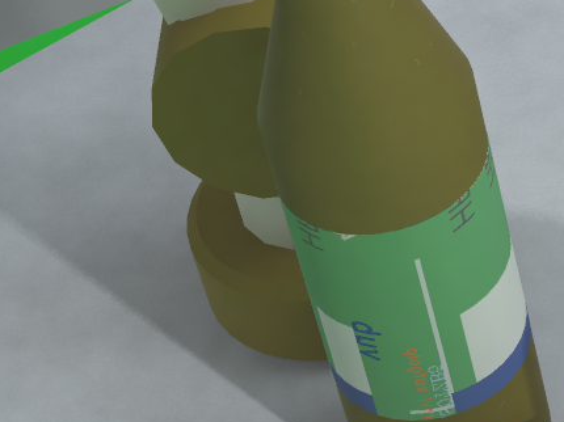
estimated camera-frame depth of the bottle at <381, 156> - 748 millimeters
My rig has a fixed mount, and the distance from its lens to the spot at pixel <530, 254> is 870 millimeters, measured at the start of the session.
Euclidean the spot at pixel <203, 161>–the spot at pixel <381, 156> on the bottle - 106 millimeters
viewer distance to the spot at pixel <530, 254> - 870 millimeters
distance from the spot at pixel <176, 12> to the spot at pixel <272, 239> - 89 millimeters
